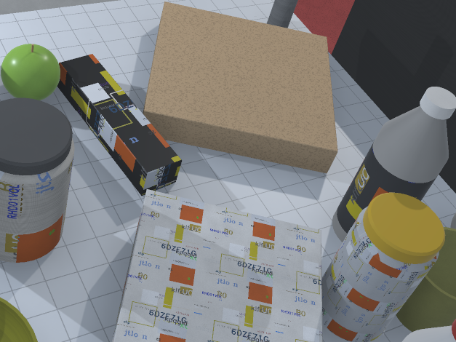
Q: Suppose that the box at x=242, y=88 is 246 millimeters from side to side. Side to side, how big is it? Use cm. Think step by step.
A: Real size ≈ 24.6 cm (as stated)
Answer: 24.6 cm
